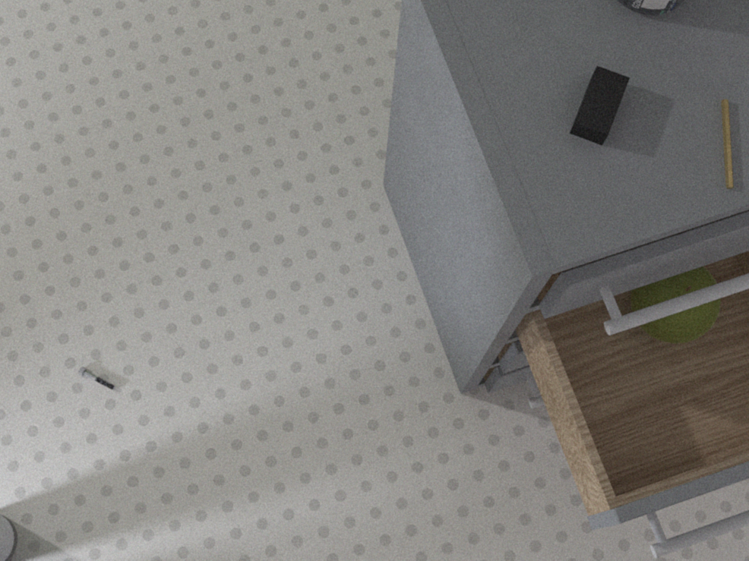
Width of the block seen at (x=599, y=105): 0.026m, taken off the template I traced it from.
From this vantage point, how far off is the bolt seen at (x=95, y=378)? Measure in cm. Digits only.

128.3

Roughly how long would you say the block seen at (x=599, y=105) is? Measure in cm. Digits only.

5.3

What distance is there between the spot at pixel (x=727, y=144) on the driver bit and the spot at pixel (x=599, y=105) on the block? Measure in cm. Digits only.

9.9

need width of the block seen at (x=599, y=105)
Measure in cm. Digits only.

2.6

